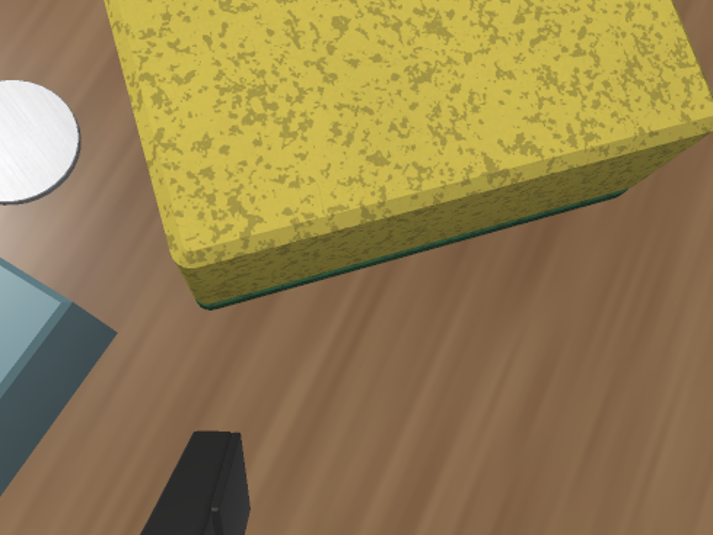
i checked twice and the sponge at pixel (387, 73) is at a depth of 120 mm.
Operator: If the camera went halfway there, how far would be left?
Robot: 60 mm
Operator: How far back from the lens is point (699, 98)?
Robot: 126 mm
